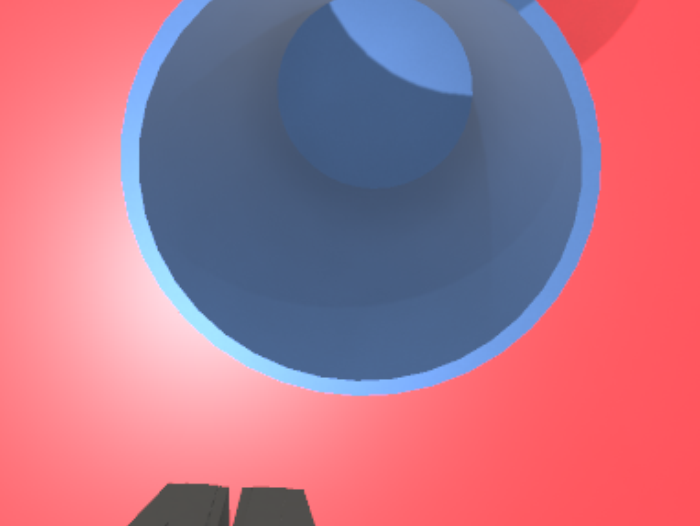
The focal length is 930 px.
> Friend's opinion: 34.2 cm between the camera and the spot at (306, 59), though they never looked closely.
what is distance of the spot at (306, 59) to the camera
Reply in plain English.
Close to 23.2 cm.
